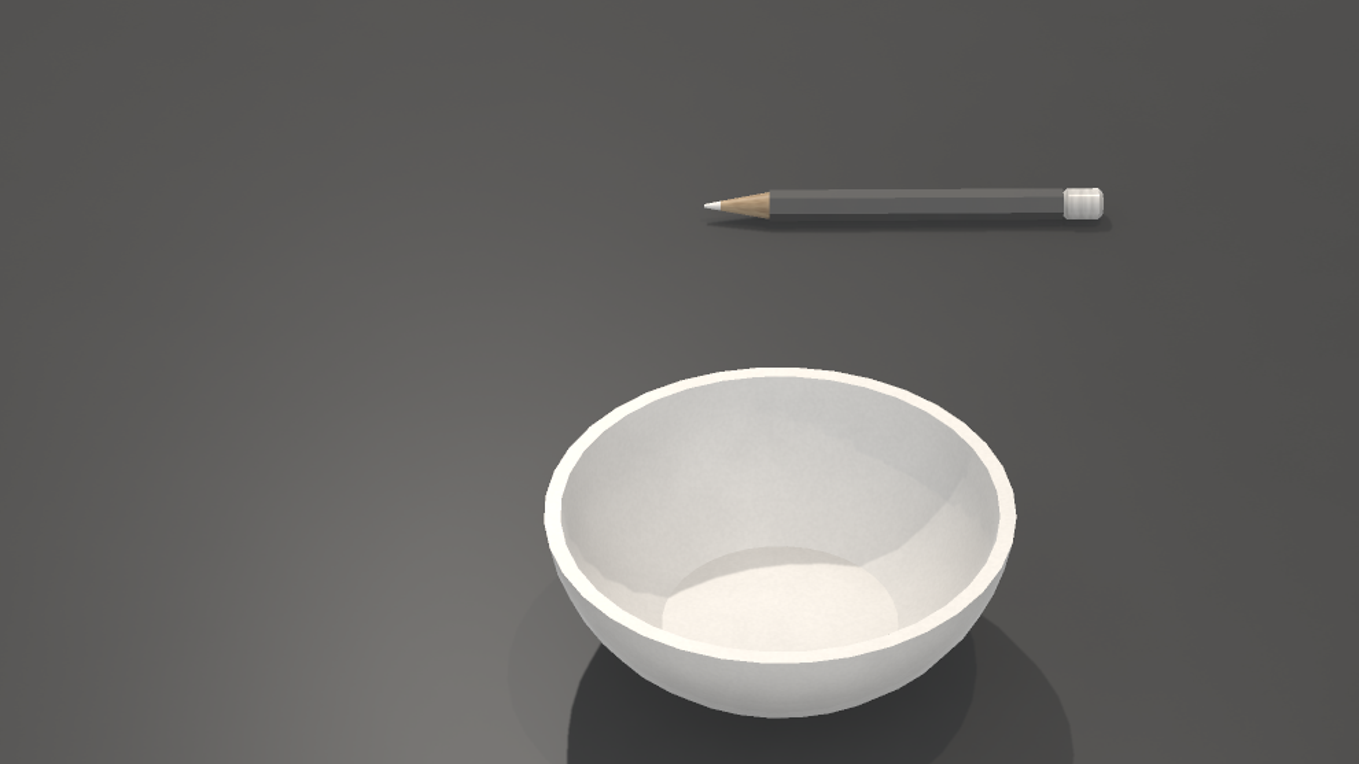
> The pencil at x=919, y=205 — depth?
691 mm
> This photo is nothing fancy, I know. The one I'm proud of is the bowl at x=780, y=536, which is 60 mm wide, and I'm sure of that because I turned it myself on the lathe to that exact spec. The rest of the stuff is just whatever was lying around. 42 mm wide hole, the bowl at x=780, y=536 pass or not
no
